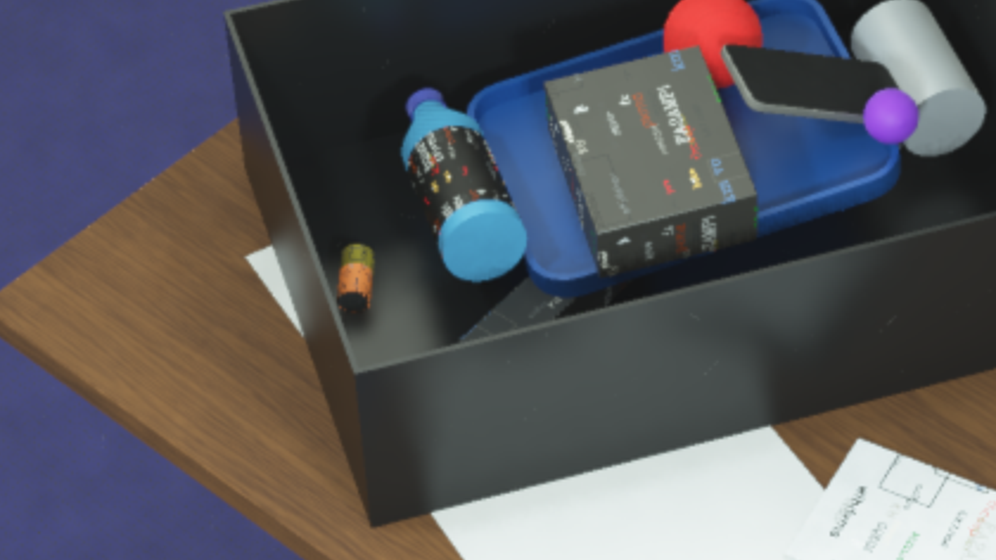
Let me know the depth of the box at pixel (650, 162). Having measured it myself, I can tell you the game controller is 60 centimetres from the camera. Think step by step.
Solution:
Real size ≈ 12.9 cm
Endpoints: (568, 181), (734, 139)
Size in pixels = √((734 − 568)² + (181 − 139)²) = 171 px
Focal length ≈ 3120 px
Depth = focal length × real size / size in pixels = 3120 × 12.9 / 171 = 235.4 cm
